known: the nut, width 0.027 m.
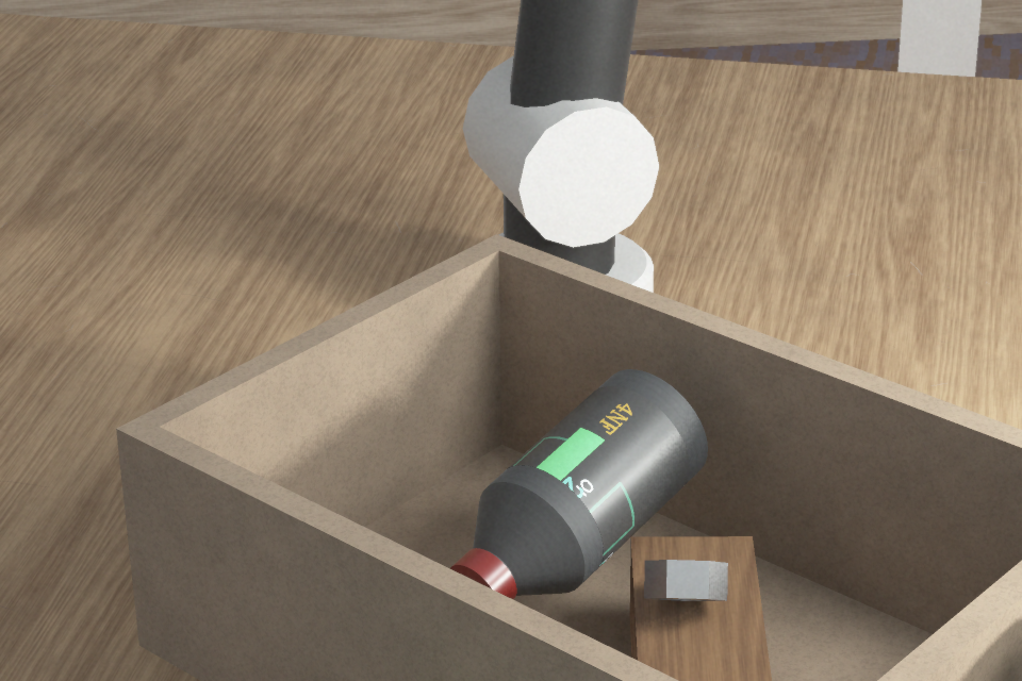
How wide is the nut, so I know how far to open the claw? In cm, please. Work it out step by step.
Real size = 2.7 cm (as stated)
There's nothing to calculate: the width is 2.7 cm.
